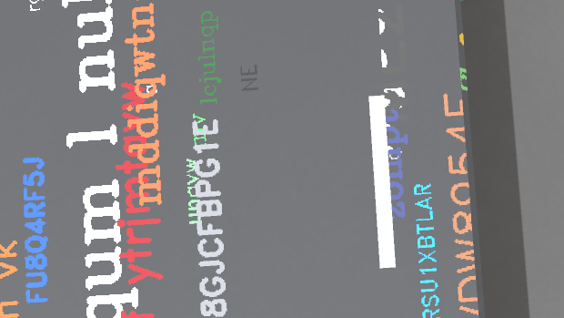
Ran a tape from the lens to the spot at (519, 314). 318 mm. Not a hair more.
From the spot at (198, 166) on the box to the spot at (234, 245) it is 10 mm.
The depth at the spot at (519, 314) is 318 mm.
